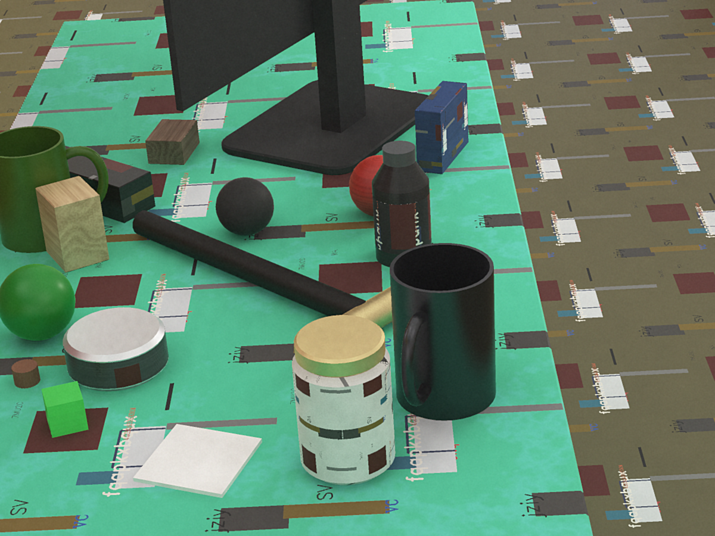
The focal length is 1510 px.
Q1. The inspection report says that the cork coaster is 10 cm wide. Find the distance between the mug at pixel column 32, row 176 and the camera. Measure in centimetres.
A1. 142.9 cm

